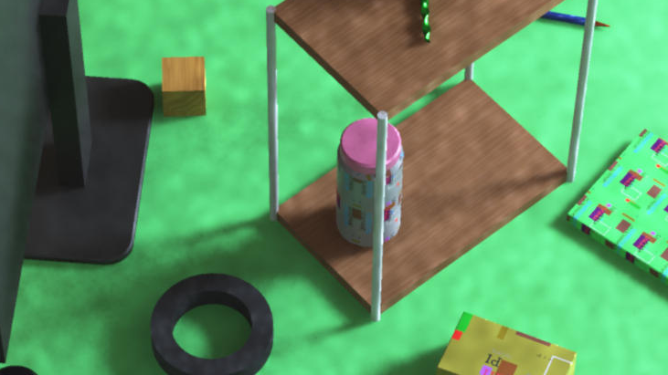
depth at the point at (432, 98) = 2.94 m
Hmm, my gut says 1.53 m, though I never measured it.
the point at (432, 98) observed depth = 2.94 m
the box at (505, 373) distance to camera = 2.7 m
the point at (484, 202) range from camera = 2.85 m
